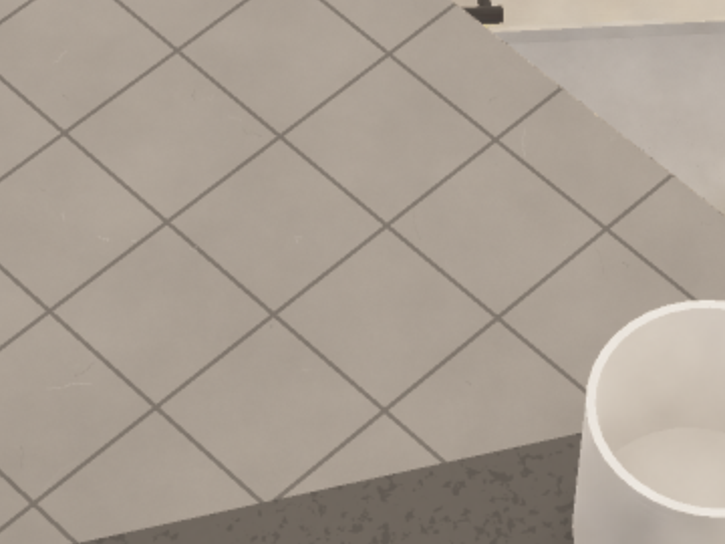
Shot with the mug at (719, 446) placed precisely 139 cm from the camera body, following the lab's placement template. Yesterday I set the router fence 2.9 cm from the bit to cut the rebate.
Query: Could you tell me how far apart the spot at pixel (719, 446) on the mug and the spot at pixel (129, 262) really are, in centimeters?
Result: I get 26.3 centimetres.
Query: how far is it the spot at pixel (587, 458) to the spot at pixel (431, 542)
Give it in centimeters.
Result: I get 9.1 centimetres.
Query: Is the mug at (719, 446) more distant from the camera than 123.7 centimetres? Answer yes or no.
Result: Yes.
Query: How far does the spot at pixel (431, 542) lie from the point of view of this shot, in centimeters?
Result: Depth: 136.8 centimetres.
